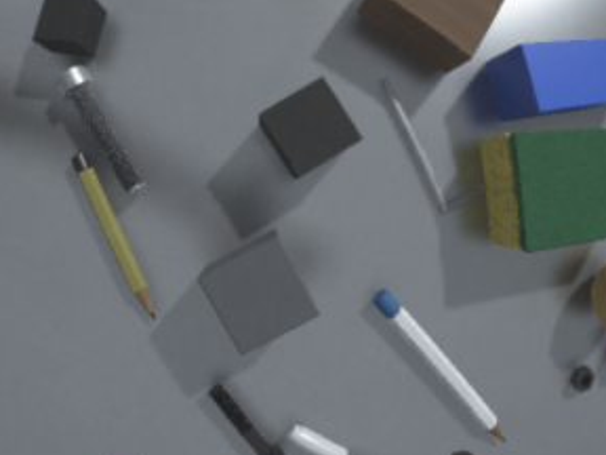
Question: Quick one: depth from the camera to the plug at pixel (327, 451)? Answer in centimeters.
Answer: 25.2

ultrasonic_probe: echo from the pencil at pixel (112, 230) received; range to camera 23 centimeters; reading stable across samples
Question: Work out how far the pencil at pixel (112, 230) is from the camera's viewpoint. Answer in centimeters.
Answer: 23

